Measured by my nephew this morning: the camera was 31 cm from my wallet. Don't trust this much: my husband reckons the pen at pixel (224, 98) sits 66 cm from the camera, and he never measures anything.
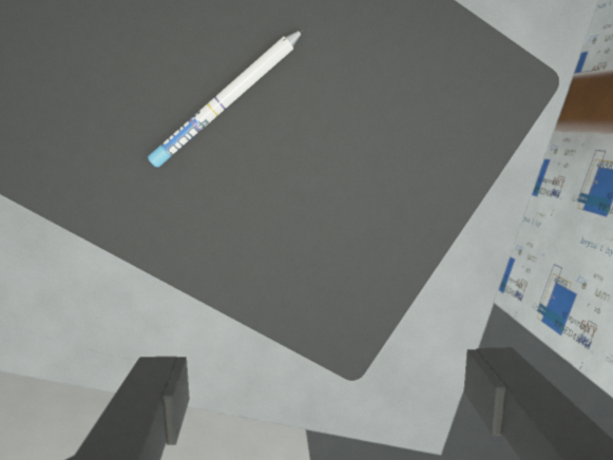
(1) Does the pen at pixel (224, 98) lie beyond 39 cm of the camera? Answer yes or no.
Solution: no
